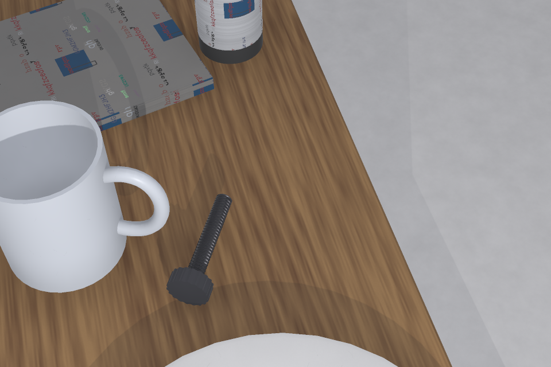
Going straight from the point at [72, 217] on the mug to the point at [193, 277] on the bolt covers 3.3 in.
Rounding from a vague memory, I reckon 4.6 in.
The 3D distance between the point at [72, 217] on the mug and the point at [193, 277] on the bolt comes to 3.3 in.
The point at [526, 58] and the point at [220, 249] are 63.1 in apart.
